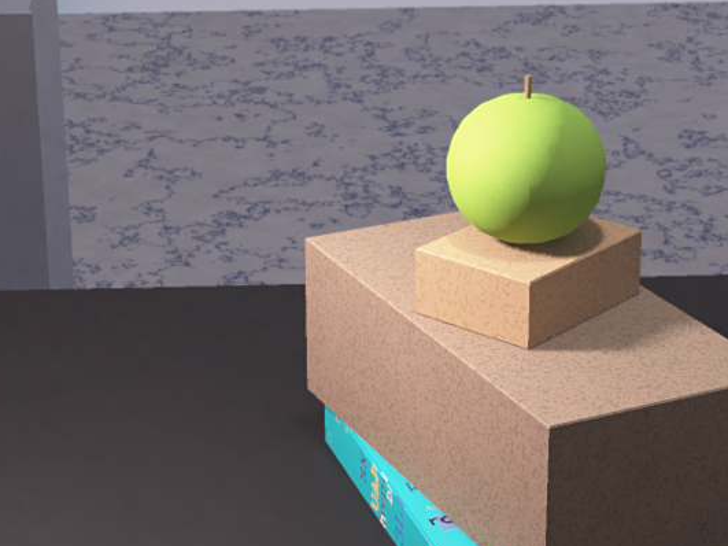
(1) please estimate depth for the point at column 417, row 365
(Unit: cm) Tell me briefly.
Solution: Depth: 93.8 centimetres.
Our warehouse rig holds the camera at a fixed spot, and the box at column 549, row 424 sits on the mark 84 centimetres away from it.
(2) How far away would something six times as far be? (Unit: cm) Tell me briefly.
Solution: Going by the figure you gave, it's 504 centimetres.
